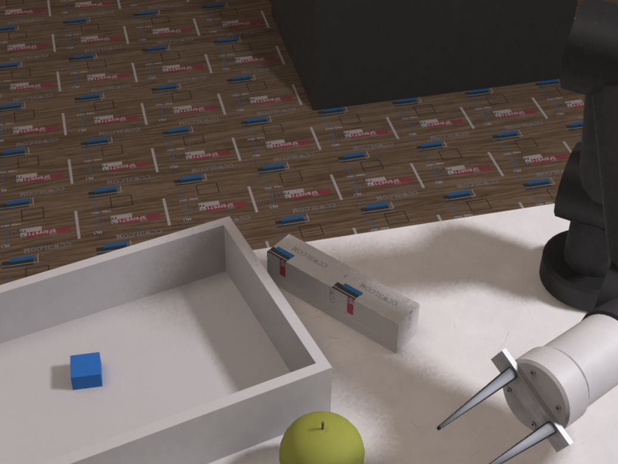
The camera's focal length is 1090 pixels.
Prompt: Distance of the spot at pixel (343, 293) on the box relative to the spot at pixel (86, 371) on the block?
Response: Roughly 28.9 cm.

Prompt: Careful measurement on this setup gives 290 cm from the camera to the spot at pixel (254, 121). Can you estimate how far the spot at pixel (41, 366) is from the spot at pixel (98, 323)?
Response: I get 7.7 cm.

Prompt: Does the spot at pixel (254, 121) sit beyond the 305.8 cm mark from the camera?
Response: no

